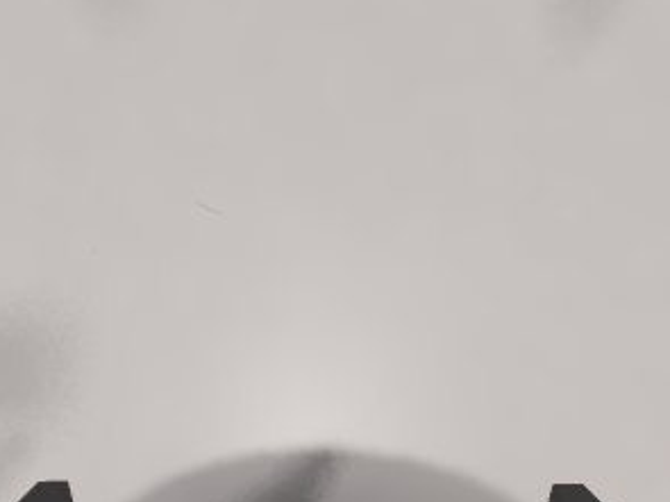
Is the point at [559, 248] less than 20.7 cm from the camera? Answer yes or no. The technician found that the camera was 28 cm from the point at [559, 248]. No.
